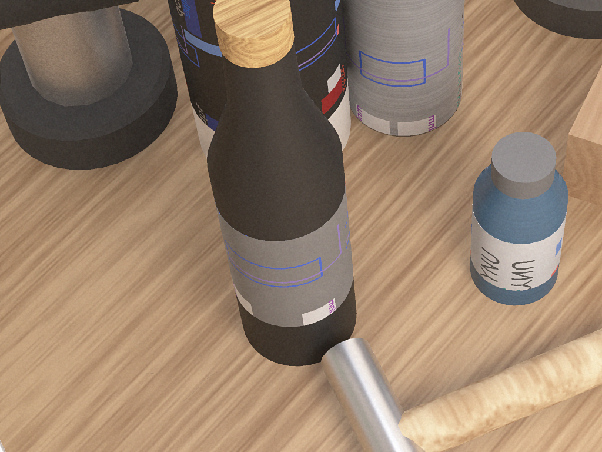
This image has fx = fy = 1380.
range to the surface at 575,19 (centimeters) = 80
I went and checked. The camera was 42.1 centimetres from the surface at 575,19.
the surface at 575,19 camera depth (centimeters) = 42.1
